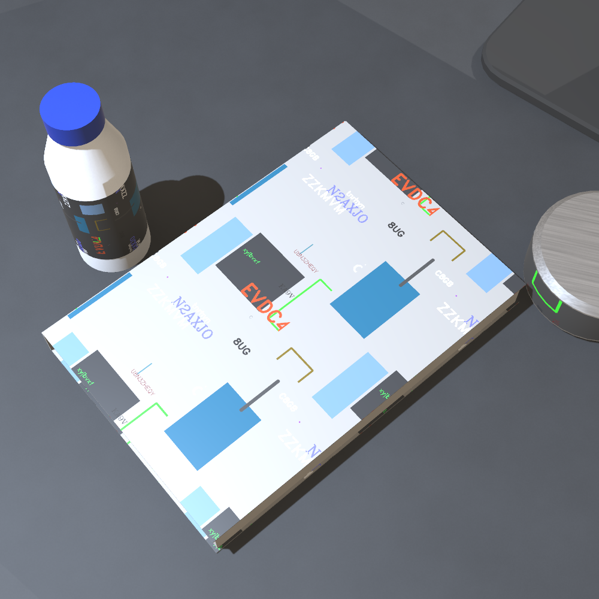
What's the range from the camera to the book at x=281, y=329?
Around 0.55 metres.
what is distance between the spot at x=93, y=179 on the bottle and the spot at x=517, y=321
Around 0.252 metres.
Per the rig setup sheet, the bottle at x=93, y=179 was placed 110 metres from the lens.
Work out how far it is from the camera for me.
110 metres can't be right. It looks like about 0.513 metres.
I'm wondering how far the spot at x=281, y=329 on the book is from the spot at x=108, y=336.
Around 0.096 metres.
